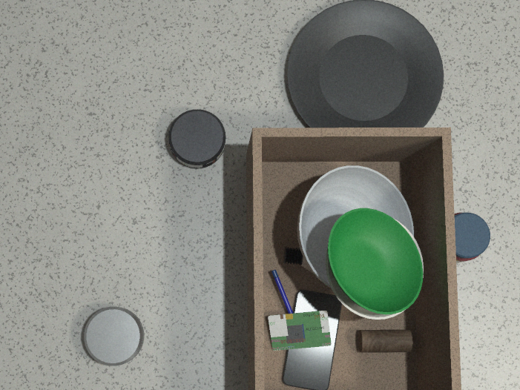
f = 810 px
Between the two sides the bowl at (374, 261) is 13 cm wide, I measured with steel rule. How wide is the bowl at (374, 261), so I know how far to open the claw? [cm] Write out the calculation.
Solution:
Real size ≈ 13.0 cm (your figure)
Answer: 13.0 cm
